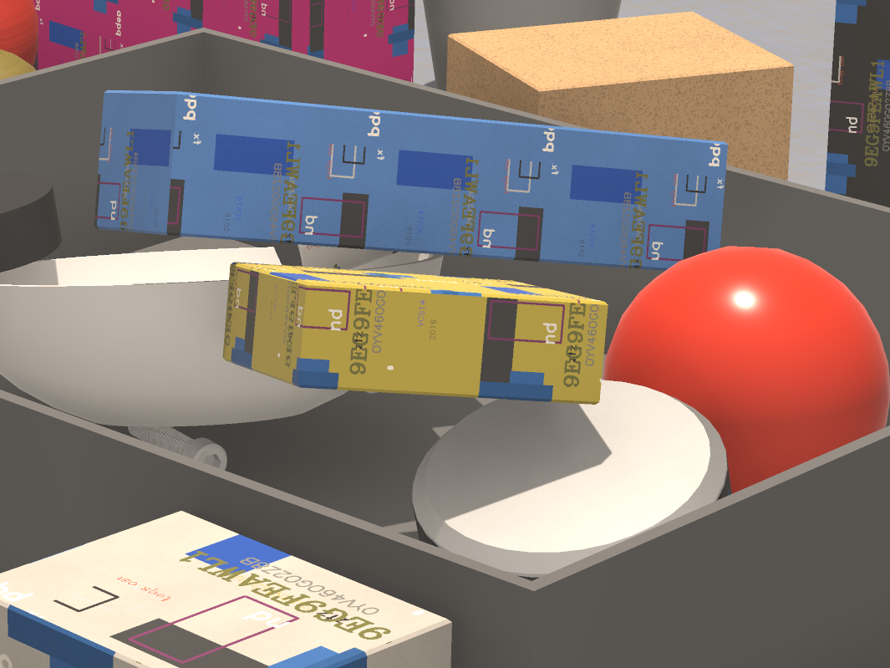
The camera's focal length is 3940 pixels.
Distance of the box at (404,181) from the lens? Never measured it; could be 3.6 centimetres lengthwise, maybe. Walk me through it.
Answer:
Actual span ≈ 18.9 cm
Opposite edges: (99, 157), (722, 205)
Span in the image = √((722 - 99)² + (205 - 157)²) = 625 px
Depth = focal length × actual span / span in the image = 3940 × 18.9 / 625 = 119.1 cm
